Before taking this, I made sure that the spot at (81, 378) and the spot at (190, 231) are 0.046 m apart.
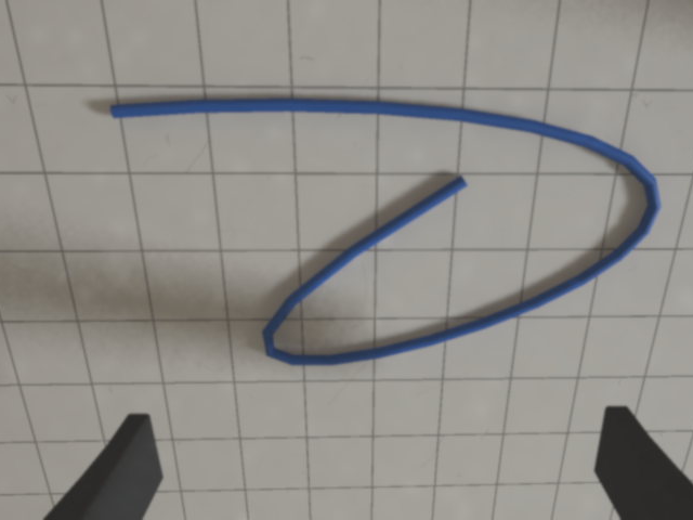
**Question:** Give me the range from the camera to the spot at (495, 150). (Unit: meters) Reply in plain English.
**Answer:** The depth is 0.1 m.

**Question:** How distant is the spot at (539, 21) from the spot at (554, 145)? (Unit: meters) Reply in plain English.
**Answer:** I get 0.023 m.

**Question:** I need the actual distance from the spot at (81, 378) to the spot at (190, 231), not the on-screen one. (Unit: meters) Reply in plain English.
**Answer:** I get 0.046 m.

